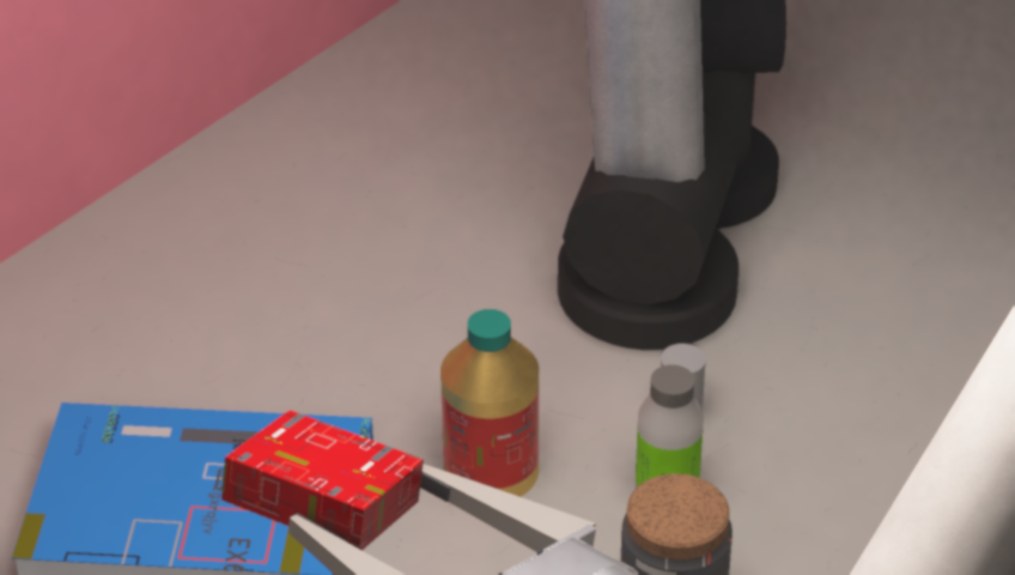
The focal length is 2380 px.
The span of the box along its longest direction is 10 cm.
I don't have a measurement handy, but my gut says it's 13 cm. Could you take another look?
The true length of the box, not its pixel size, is 10 cm.
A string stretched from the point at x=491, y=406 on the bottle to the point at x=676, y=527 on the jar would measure 18 cm.
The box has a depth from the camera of 128 cm.
